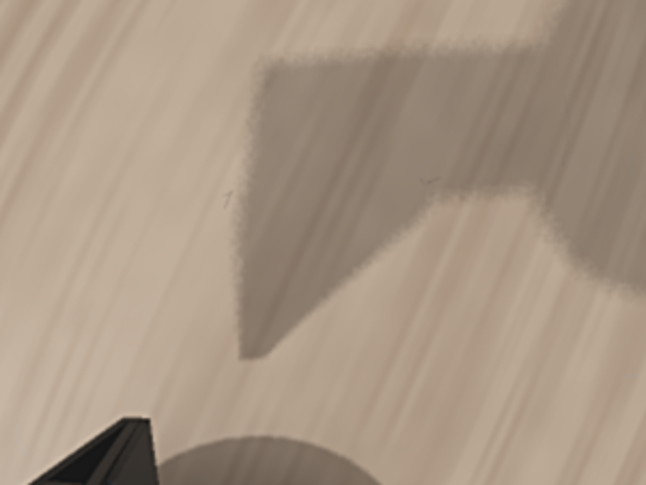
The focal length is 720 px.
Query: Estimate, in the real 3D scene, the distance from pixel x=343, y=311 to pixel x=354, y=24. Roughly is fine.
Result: 0.06 meters
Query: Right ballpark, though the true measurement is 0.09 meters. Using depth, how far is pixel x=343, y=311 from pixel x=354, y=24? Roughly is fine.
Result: 0.09 meters
